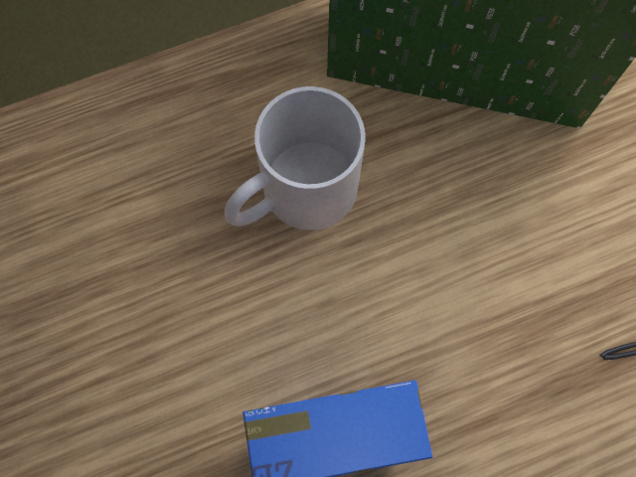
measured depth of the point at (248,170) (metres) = 0.608
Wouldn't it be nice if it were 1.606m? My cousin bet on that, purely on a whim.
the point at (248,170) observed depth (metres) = 0.608
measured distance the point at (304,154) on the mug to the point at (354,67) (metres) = 0.078
